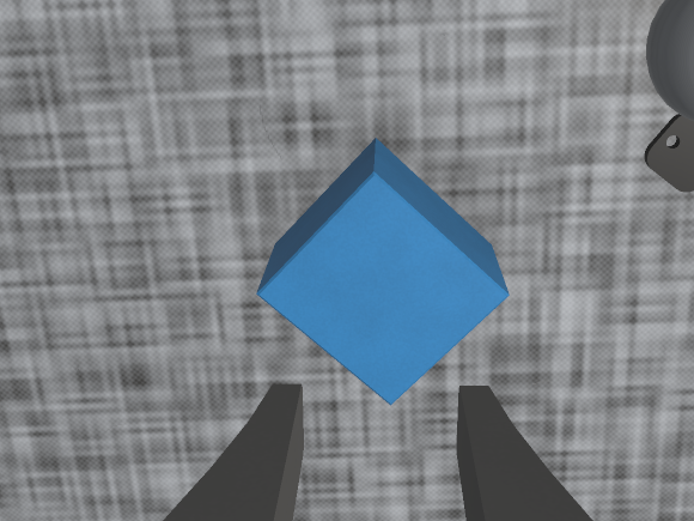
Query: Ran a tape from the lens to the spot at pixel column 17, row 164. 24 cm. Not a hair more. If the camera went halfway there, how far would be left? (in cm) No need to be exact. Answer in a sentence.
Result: That comes to 12 cm.
